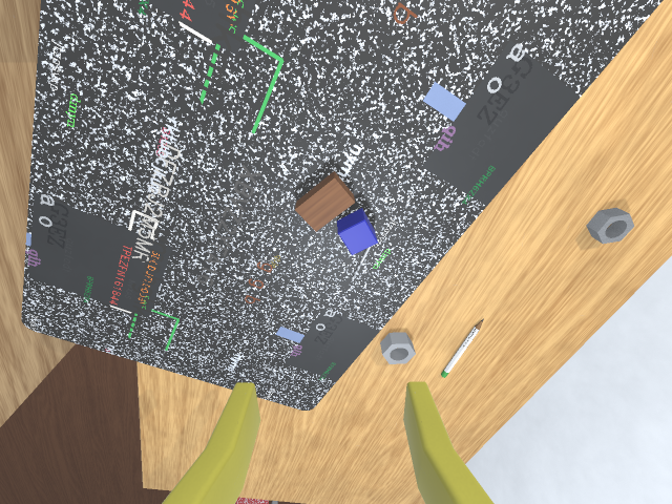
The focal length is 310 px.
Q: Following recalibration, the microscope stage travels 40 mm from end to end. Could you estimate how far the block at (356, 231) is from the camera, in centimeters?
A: Approx. 30.1cm
